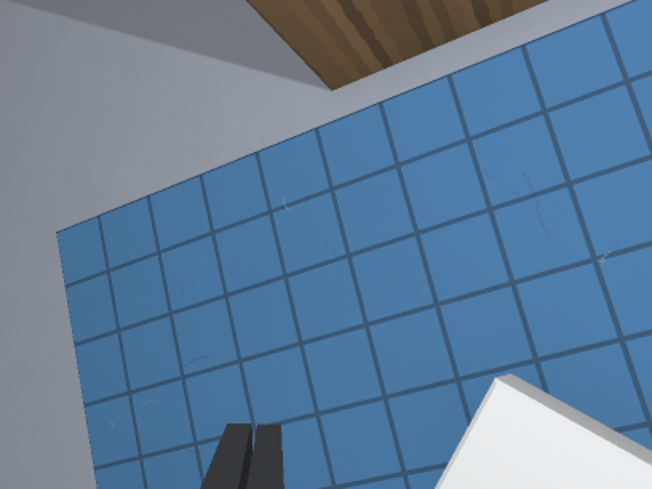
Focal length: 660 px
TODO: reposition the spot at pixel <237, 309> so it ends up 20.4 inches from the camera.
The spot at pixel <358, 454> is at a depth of 10.1 inches.
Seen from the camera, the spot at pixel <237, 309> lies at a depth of 11.2 inches.
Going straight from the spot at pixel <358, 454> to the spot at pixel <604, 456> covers 4 inches.
